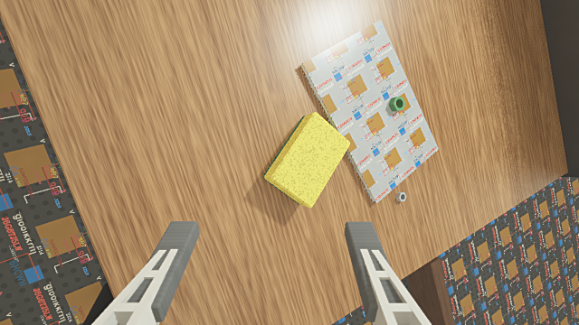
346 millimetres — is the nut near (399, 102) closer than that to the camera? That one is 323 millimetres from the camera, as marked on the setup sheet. Yes.
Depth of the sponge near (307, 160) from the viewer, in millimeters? 258 millimetres from the camera.
